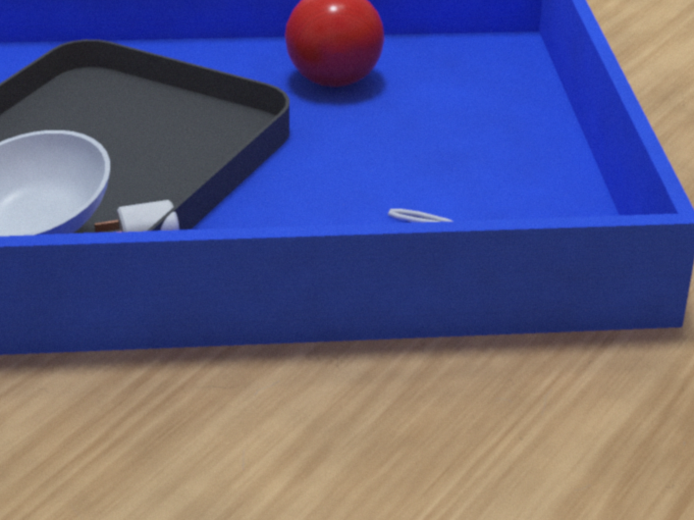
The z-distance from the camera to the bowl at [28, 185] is 928 mm.
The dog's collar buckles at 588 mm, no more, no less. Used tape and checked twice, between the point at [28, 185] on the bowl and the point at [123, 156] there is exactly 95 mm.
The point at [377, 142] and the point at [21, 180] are 238 mm apart.
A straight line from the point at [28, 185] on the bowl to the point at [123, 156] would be 95 mm long.
